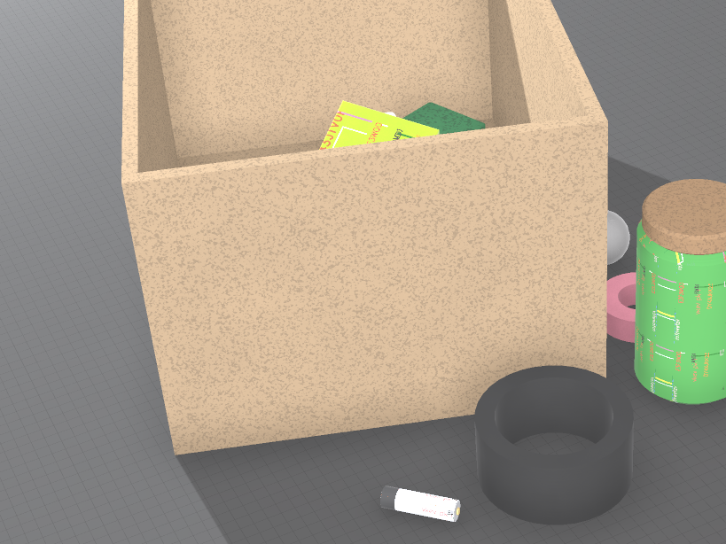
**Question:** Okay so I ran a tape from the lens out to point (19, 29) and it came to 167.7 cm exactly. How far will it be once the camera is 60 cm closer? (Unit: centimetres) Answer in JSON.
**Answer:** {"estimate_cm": 107.7}

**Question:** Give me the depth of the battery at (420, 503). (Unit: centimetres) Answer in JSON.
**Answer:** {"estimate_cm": 104.4}

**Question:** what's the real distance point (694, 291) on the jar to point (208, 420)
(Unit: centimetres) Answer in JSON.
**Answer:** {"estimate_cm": 33.4}

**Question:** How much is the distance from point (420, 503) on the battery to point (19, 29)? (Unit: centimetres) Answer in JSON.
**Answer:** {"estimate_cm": 84.1}

